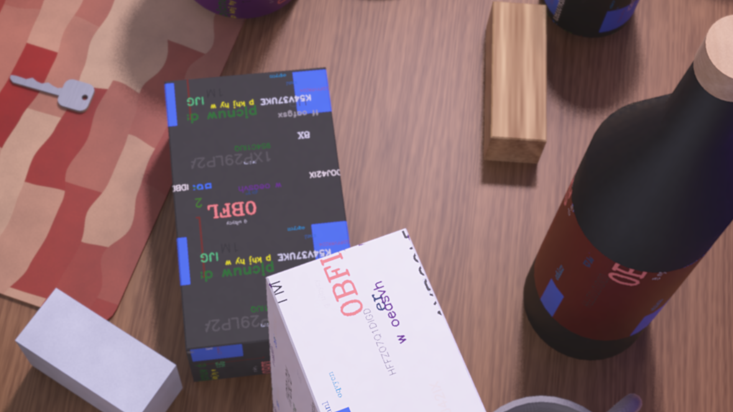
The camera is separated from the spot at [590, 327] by 0.719 meters.
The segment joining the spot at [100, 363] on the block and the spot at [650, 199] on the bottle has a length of 0.308 meters.
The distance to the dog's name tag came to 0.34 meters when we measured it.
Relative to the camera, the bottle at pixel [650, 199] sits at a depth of 0.585 meters.
